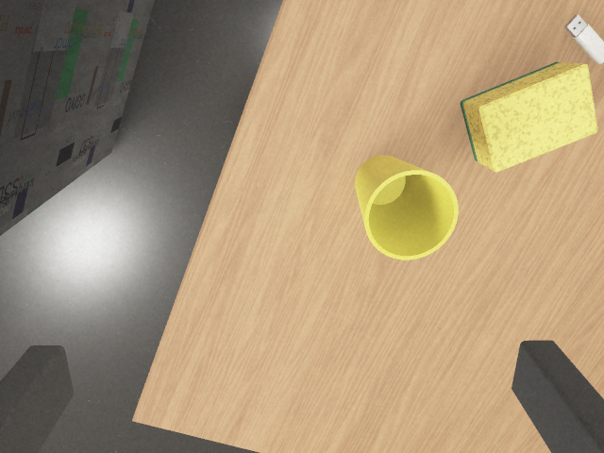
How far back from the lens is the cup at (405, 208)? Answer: 409 millimeters.
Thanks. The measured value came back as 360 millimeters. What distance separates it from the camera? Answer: The camera is 360 millimeters from the cup at (405, 208).
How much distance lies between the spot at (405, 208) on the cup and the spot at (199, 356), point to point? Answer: 217 millimeters
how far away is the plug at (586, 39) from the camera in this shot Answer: 341 millimeters from the camera.
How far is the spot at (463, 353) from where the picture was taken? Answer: The depth is 440 millimeters.
